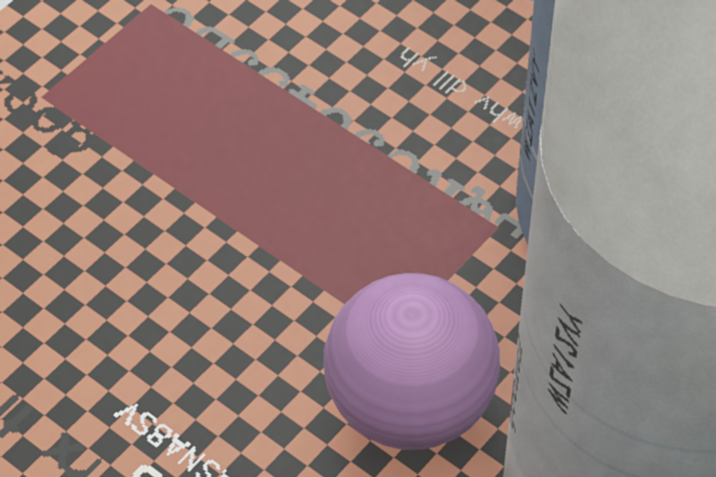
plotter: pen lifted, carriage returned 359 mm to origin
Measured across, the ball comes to 46 mm.
